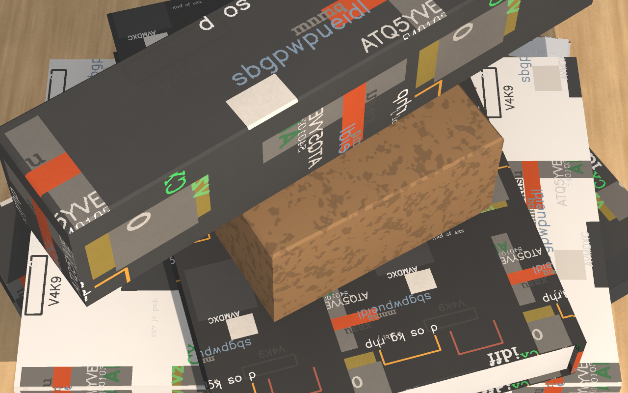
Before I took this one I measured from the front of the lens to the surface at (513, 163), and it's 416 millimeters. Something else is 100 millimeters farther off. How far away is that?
516 millimeters

